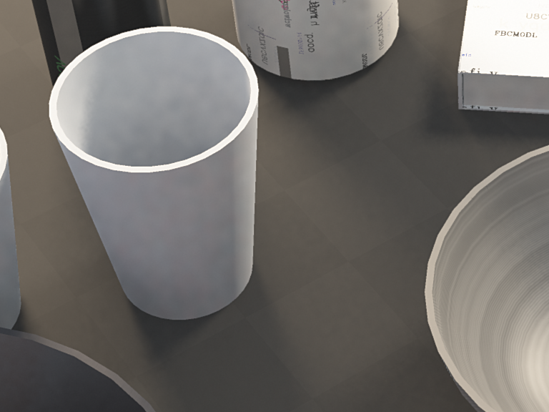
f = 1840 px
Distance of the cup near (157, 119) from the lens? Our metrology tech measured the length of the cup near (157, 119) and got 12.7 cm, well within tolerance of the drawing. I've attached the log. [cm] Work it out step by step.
True span = 12.7 cm (given)
Edge pixels: (146, 312), (156, 27)
Span in the image = sqrt((156 - 146)^2 + (312 - 27)^2) = 285 px
Depth = focal length * true span / span in the image = 1840 * 12.7 / 285 = 82.0 cm
